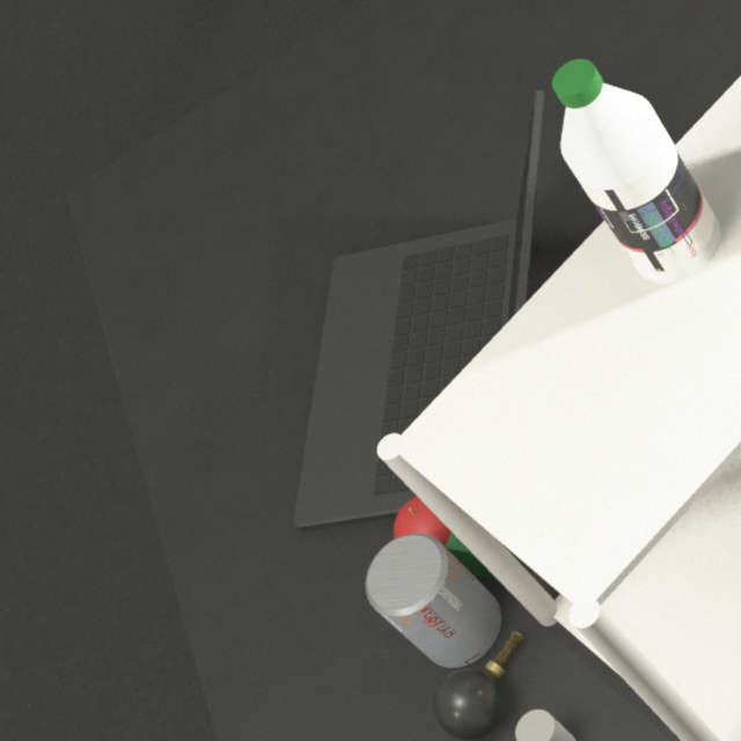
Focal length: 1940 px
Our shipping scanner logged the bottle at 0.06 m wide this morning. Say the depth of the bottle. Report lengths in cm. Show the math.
Actual size = 6.0 cm (given)
Opposite edges: (589, 195), (672, 142)
Size in the image = sqrt((672 - 589)**2 + (195 - 142)**2) = 98 px
Distance = focal length * actual size / size in the image = 1940 * 6.0 / 98 = 118.8 cm
